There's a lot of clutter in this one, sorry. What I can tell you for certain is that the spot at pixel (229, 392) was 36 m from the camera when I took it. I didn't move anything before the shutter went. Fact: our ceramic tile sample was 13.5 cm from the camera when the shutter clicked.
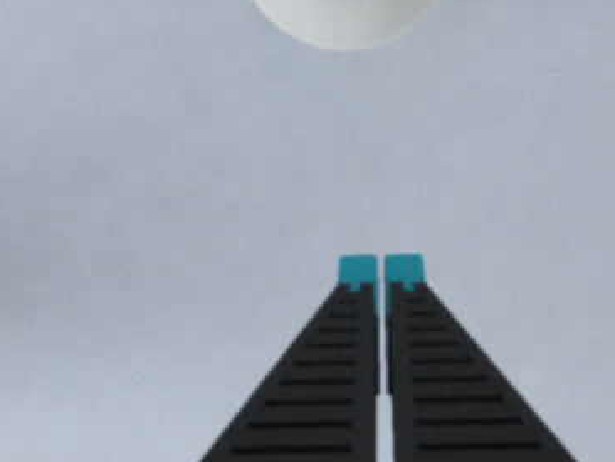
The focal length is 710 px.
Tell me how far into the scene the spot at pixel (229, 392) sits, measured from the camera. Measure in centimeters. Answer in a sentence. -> Roughly 36 cm. The 36 m figure must have the wrong number or unit.
